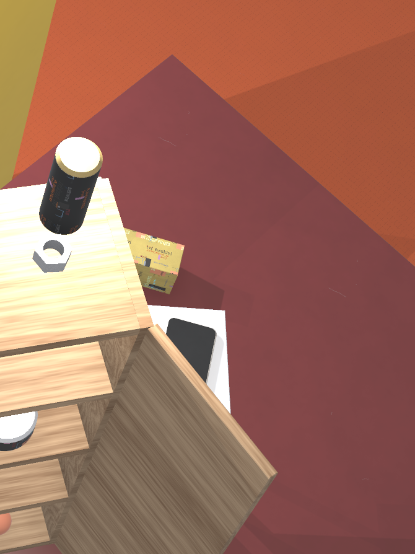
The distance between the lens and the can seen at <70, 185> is 1.91 m.
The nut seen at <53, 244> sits 1.98 m from the camera.
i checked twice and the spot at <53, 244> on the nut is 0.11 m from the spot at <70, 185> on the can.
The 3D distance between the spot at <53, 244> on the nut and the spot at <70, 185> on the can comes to 0.11 m.
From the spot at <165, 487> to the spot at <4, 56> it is 1.42 m.
